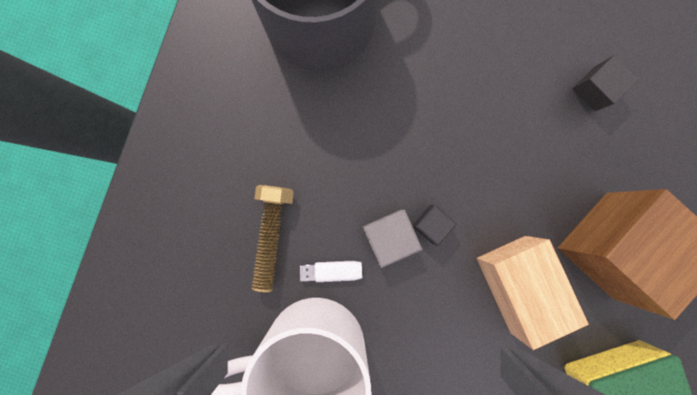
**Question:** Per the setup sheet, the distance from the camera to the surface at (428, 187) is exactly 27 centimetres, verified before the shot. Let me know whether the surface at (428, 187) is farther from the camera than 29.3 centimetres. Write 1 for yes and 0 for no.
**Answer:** 0

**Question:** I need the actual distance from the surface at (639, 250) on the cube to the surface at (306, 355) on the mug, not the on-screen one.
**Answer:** From the surface at (639, 250) on the cube to the surface at (306, 355) on the mug it is 20.5 centimetres.

